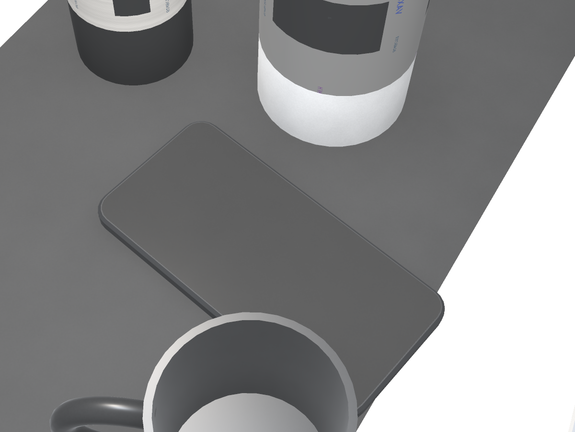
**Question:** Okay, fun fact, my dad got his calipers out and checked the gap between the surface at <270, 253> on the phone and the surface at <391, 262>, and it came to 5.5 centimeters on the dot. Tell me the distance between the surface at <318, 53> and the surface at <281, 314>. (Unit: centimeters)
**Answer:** 11.5 centimeters

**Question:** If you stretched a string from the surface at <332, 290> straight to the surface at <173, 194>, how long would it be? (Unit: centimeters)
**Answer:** 8.7 centimeters

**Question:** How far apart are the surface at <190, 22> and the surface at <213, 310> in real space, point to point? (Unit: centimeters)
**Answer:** 15.5 centimeters

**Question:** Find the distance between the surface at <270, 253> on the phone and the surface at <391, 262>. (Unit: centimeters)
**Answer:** 5.5 centimeters

